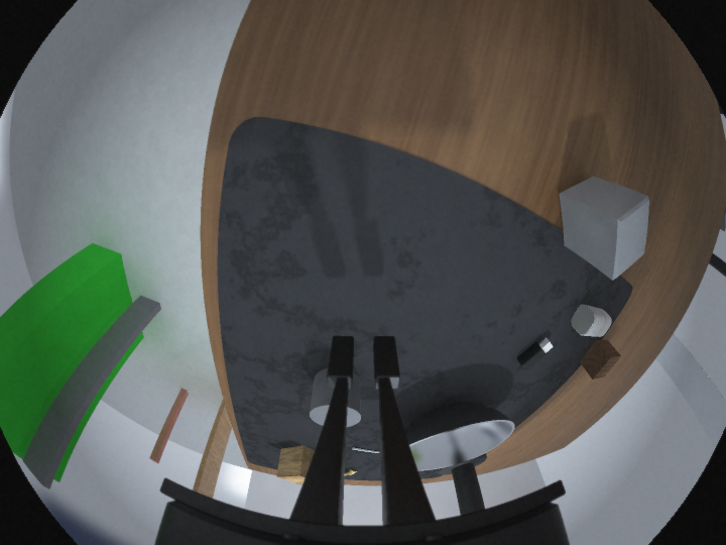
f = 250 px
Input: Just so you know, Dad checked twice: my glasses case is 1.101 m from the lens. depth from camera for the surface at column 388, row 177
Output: 0.112 m.
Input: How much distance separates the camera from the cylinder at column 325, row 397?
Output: 0.152 m.
